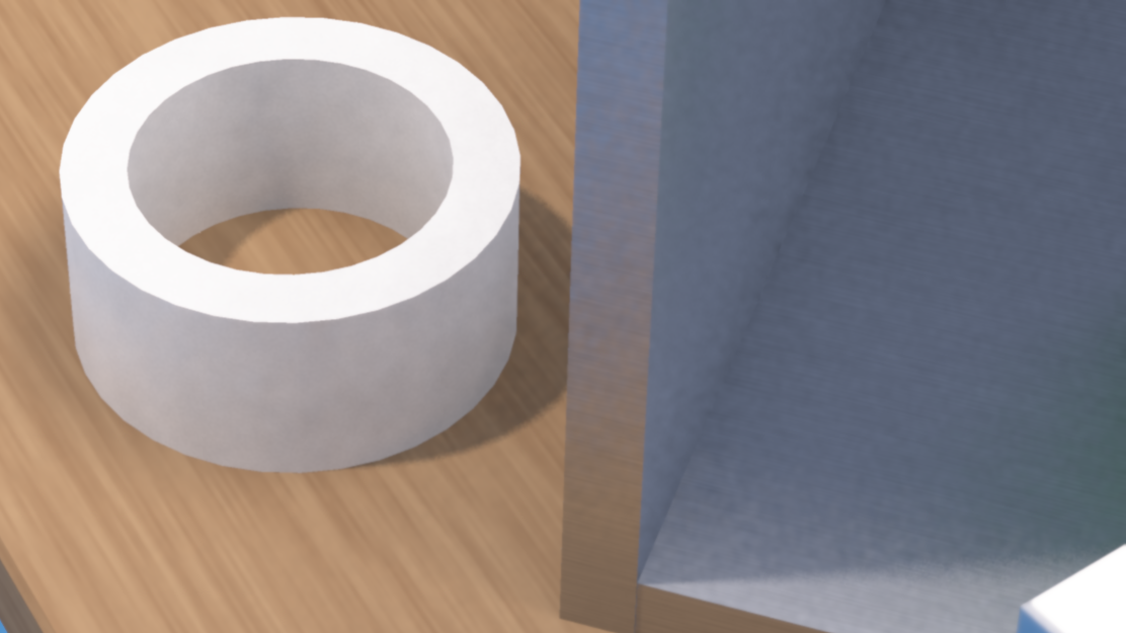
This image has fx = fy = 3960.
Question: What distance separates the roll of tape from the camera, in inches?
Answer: 34.8

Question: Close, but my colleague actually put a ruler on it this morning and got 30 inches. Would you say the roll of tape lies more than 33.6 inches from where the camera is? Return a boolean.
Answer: False

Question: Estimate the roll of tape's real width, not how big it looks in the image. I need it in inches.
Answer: 3.5

